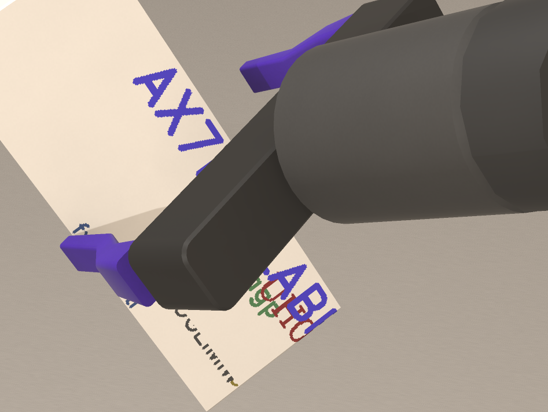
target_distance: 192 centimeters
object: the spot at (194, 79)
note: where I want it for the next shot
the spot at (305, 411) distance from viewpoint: 158 centimeters
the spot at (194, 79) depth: 229 centimeters
